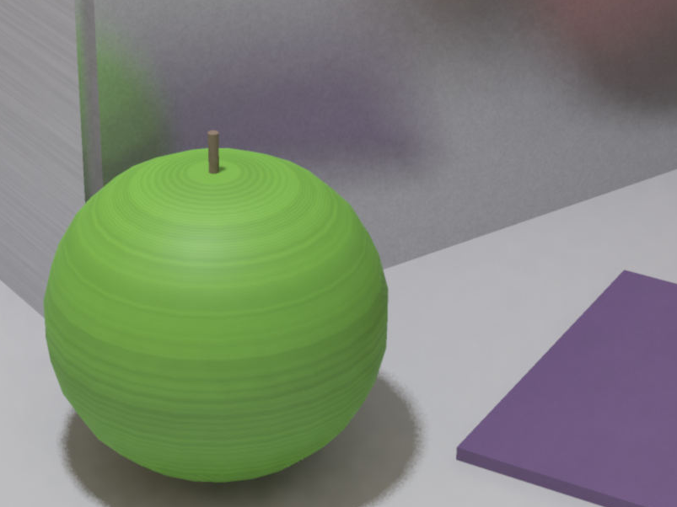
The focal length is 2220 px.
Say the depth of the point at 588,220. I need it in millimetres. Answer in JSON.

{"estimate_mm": 666}

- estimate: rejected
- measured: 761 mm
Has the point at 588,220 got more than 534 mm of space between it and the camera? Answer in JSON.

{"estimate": true}

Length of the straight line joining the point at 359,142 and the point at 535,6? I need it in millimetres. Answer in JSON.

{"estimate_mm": 76}

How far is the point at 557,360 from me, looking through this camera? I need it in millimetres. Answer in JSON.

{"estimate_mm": 672}

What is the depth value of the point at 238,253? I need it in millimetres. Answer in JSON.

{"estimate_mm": 573}

